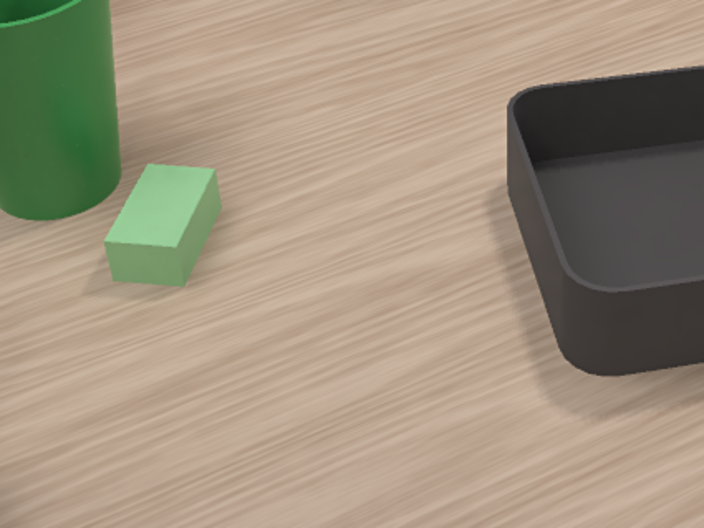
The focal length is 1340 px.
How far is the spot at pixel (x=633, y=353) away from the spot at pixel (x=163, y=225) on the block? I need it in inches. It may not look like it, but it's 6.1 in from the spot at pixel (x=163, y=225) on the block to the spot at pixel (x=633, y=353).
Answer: 6.1
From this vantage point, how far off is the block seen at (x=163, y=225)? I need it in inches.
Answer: 17.3
